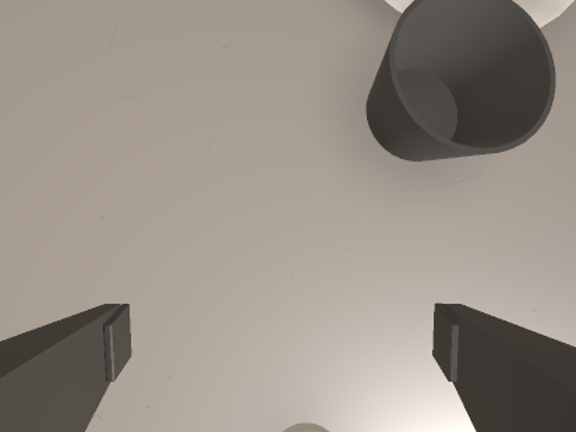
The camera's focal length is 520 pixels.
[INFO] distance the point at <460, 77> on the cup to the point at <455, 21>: 4.3 centimetres
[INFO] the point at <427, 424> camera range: 30.8 centimetres
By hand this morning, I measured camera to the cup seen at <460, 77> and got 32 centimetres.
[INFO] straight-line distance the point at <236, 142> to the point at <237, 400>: 14.6 centimetres
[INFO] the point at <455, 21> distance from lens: 28.6 centimetres
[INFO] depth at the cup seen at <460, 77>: 32 centimetres
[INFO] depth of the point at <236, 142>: 30.8 centimetres
